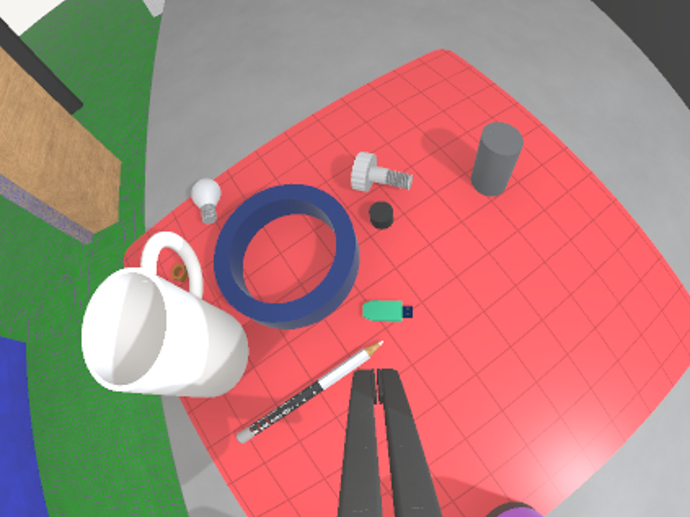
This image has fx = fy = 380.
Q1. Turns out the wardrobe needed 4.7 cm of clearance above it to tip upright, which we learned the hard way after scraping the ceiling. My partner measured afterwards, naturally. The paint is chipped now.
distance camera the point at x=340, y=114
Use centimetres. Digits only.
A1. 31.7

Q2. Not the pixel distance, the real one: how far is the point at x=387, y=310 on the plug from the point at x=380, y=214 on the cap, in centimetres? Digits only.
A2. 6.7

